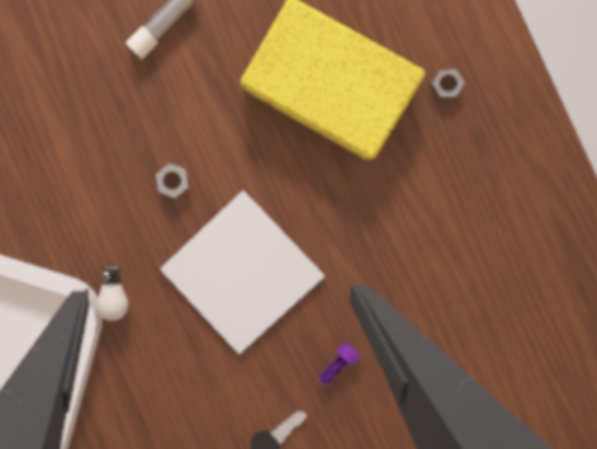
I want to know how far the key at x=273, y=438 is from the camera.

16.2 inches

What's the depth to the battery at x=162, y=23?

14.5 inches

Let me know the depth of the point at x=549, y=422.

16.7 inches

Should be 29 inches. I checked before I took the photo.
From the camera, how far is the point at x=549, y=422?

29 inches

